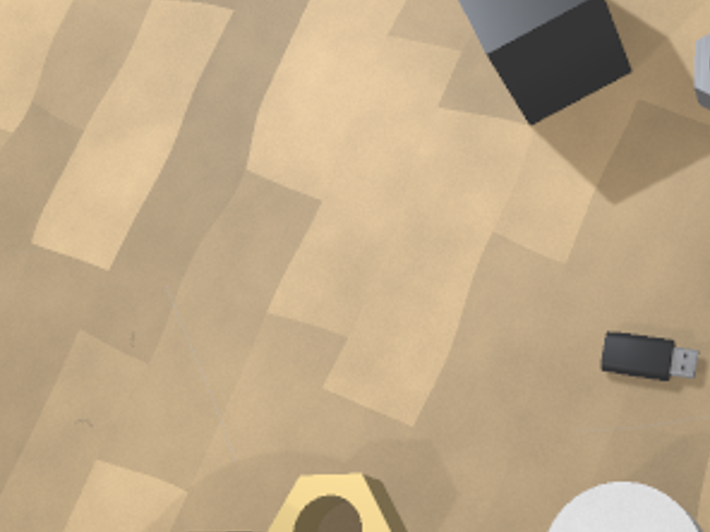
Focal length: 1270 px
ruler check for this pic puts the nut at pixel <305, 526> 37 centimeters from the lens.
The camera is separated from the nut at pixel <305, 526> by 37 centimeters.
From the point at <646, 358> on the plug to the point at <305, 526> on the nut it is 10.8 centimeters.
